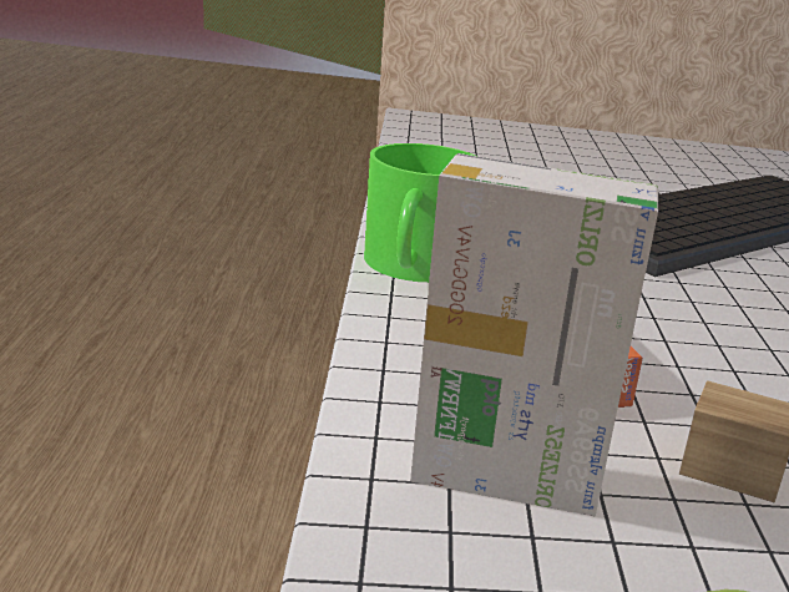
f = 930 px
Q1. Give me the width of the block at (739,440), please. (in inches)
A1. 1.9 inches

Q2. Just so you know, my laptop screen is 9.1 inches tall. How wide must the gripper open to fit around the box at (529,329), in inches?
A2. 3.6 inches

